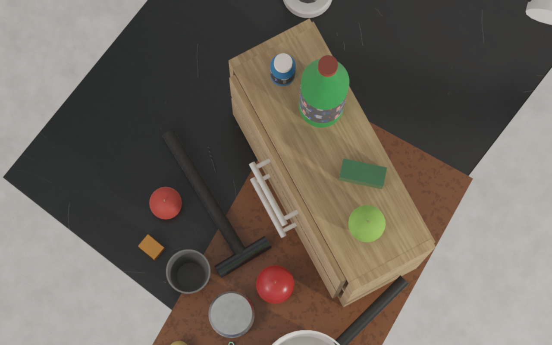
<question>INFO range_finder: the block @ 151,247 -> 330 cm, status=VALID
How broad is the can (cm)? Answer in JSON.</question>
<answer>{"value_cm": 9}</answer>
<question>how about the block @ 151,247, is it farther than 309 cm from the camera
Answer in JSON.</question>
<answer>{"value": true}</answer>
